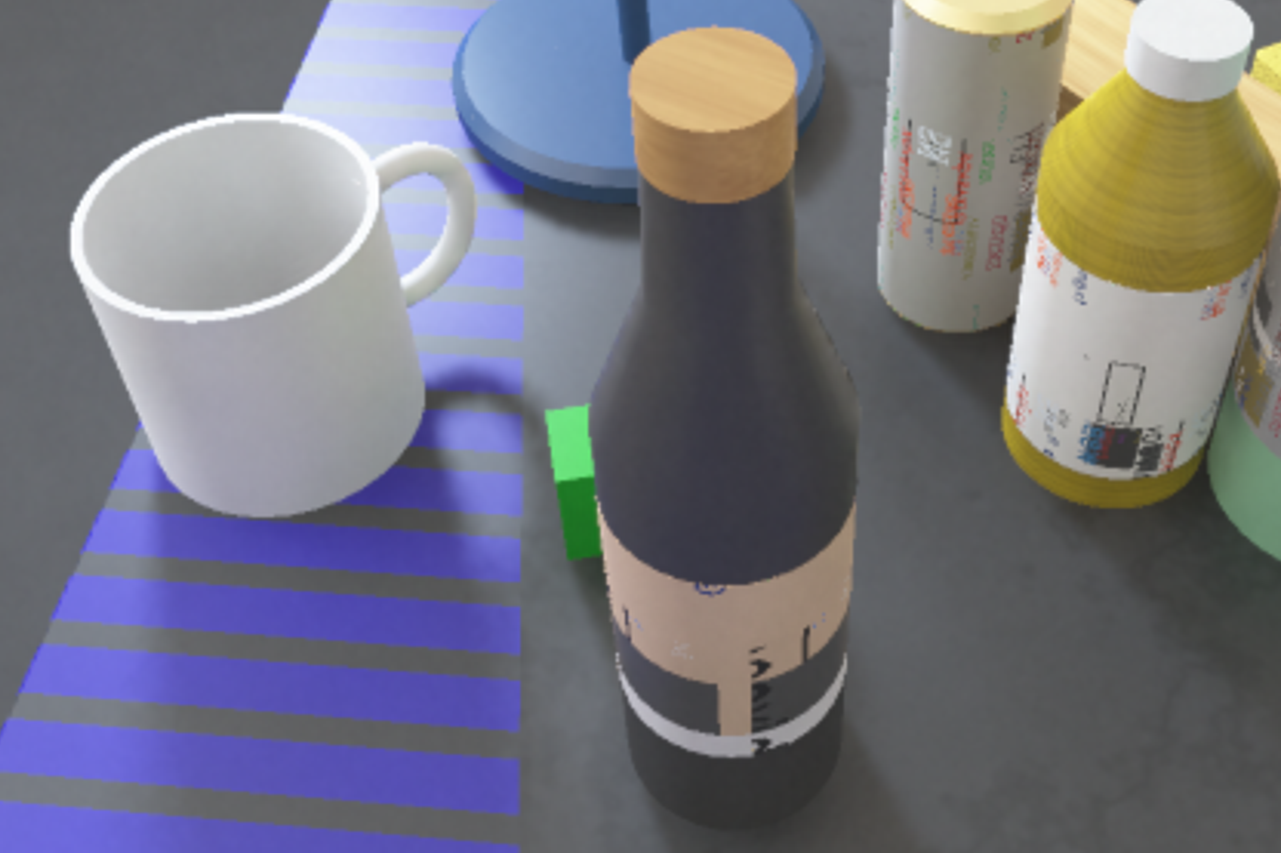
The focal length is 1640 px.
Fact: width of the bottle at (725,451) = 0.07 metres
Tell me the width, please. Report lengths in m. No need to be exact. 0.07 metres
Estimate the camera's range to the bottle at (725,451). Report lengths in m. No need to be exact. About 0.41 metres
